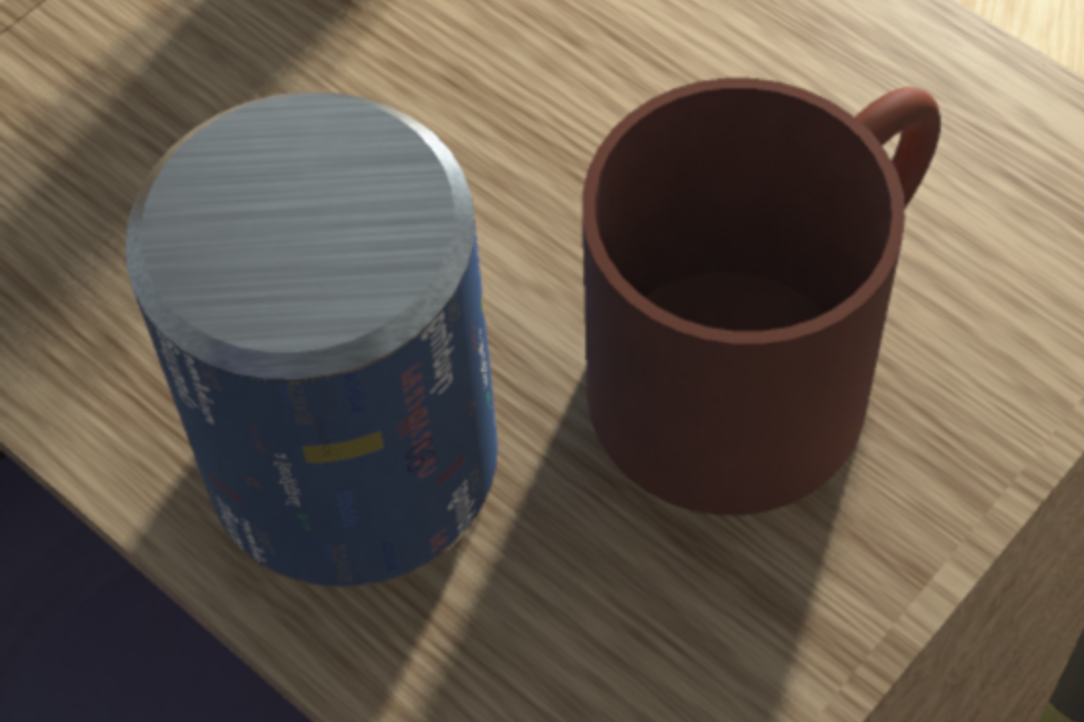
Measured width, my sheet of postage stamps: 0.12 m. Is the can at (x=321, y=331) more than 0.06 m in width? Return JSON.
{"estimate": true}
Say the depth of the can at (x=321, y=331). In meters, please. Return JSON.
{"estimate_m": 0.42}
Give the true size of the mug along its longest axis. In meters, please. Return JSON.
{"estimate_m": 0.11}
